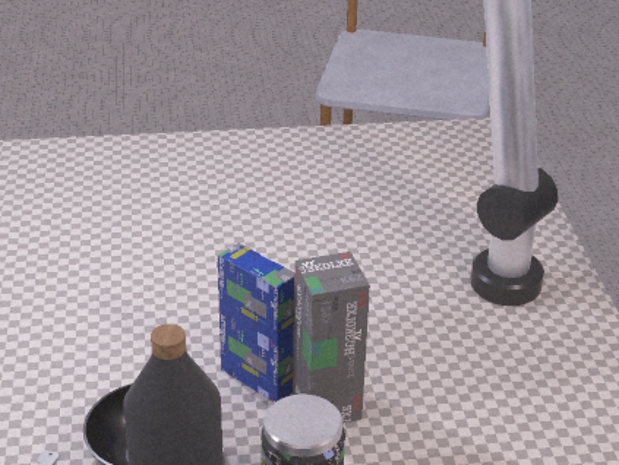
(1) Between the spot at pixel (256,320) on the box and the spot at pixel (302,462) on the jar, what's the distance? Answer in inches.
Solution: ~8.9 in
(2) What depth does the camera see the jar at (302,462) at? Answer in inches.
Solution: ~46.9 in
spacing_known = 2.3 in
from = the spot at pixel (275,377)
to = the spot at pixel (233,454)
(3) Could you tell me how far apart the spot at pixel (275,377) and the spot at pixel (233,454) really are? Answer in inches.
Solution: 2.3 in
